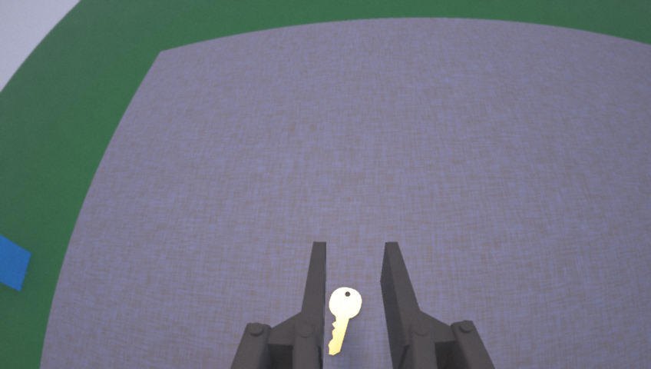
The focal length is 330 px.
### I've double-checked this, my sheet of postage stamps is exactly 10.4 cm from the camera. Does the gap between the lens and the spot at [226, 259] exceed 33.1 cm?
nope

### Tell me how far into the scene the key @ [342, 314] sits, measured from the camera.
about 19.2 cm

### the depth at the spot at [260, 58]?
about 35.2 cm

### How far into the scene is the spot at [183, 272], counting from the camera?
about 22.6 cm

